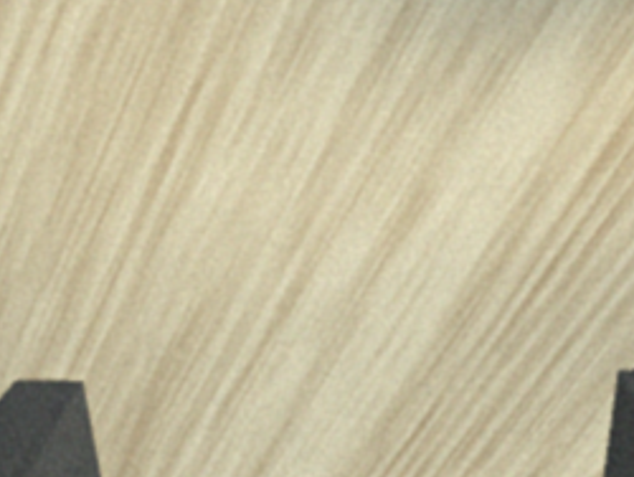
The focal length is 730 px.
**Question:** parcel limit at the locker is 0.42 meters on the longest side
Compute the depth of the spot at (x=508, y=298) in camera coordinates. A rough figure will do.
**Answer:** 0.28 meters, roughly.

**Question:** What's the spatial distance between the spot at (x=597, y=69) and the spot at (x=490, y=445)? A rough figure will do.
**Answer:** It's about 0.16 meters.

